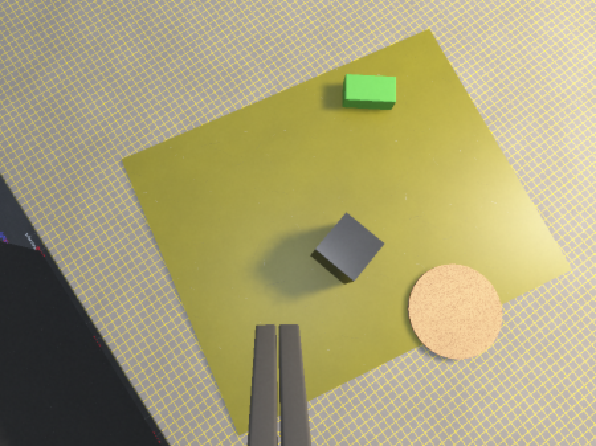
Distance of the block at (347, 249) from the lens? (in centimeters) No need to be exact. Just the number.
35
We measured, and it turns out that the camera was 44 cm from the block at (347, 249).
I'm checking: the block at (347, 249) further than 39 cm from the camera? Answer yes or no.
Yes.
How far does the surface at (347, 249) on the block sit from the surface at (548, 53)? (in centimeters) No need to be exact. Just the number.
44
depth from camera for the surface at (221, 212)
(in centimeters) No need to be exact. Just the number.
50
